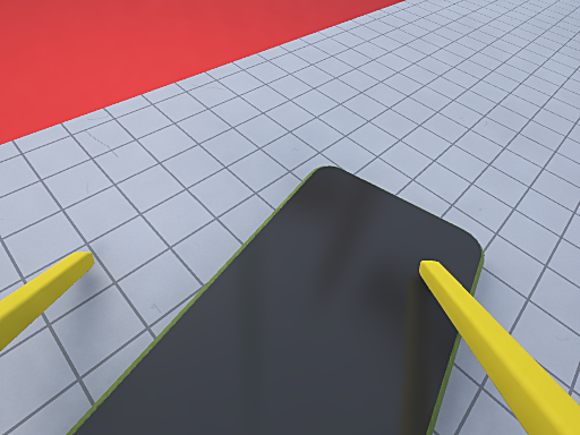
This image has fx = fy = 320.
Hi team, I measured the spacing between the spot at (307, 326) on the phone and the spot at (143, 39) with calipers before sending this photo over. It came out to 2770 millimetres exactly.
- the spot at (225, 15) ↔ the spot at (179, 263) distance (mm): 3113
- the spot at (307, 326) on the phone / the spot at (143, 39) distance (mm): 2770
